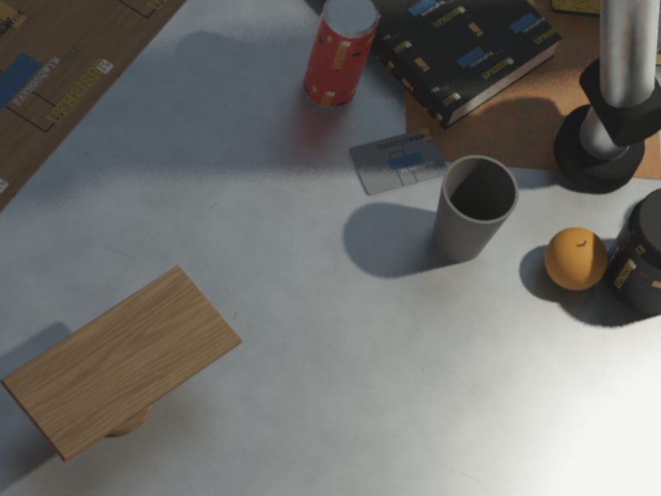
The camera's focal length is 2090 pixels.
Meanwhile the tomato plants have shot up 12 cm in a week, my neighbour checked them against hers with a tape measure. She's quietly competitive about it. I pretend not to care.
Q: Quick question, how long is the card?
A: About 8 cm
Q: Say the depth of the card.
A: About 204 cm
